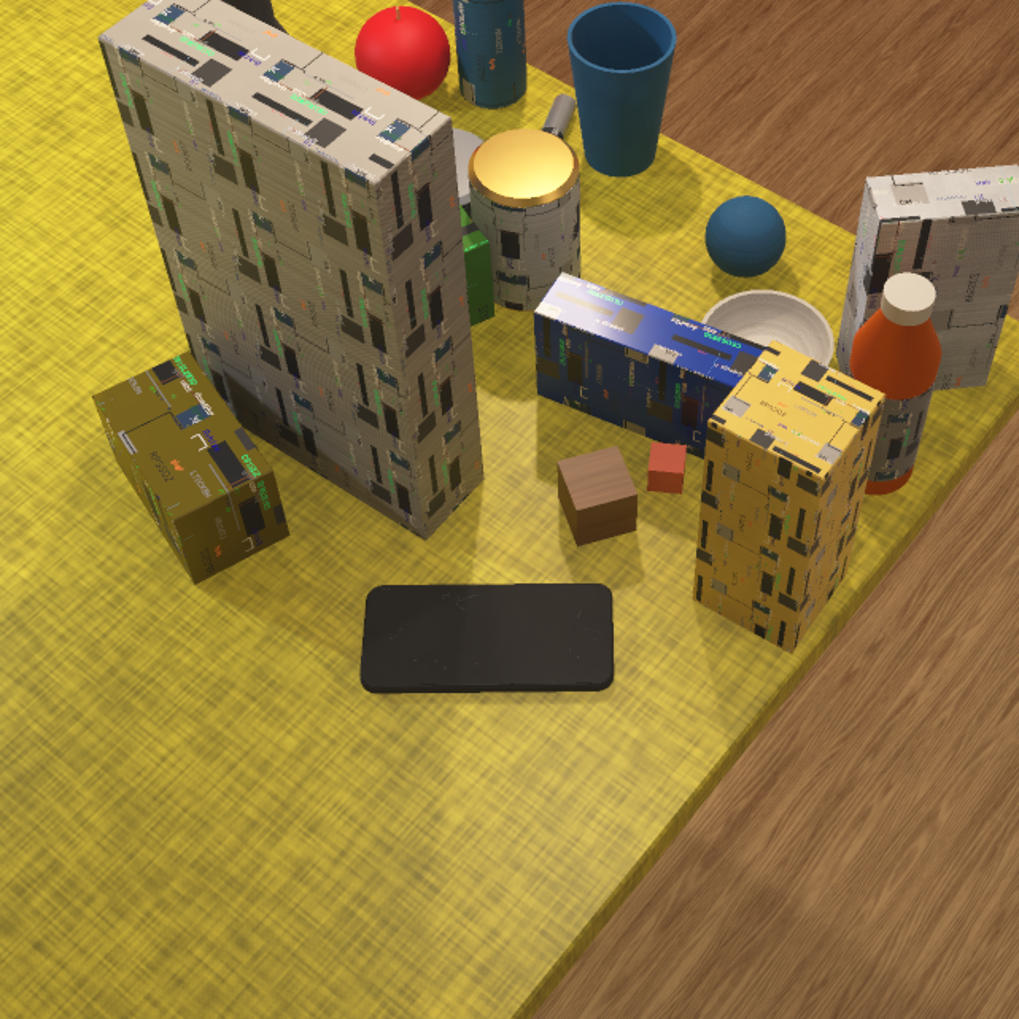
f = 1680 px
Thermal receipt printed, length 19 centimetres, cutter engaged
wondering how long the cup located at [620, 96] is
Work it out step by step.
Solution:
Depth ≈ 123.3 cm
Endpoints: (621, 2), (621, 177)
Apparent span = 177 - 2 = 175 px
Actual span = depth × apparent span / focal length = 123.3 × 175 / 1680 = 12.8 cm
